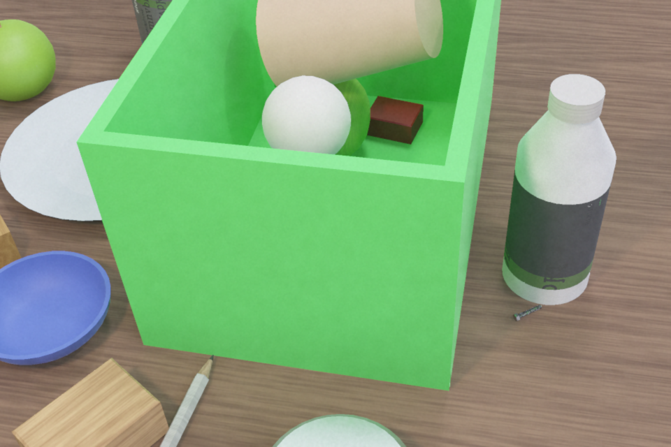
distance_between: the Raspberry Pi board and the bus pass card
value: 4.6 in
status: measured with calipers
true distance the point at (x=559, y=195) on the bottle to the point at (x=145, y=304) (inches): 10.2
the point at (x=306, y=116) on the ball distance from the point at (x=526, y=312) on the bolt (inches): 7.6
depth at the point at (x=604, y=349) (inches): 21.2
